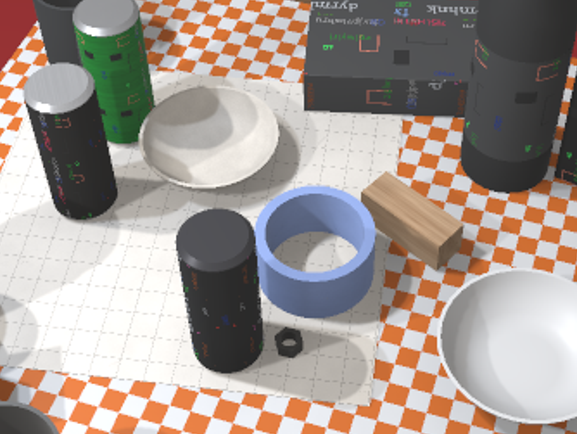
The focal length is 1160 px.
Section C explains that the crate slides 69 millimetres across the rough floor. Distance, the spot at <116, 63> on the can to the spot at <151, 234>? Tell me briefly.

141 millimetres or so.

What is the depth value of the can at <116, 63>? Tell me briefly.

Approximately 929 millimetres.

